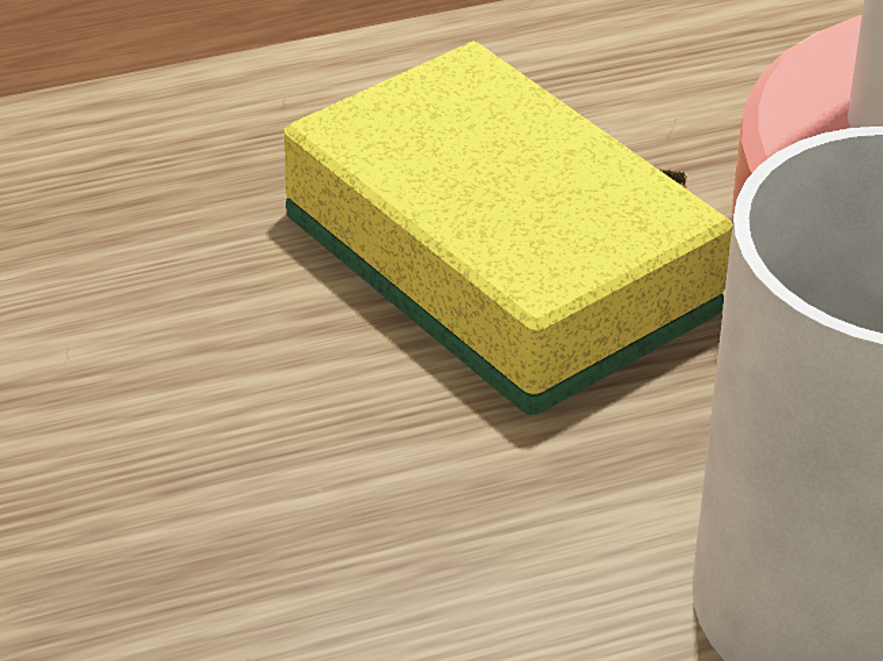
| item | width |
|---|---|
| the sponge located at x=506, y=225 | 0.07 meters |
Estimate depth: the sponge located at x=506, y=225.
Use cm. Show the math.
Actual span = 7.0 cm, as given
Opposite edges: (417, 322), (586, 119)
Span in pixels = √((586 − 417)² + (322 − 119)²) = 264 px
Focal length ≈ 2530 px
Depth = focal length × actual span / span in pixels = 2530 × 7.0 / 264 = 67.1 cm
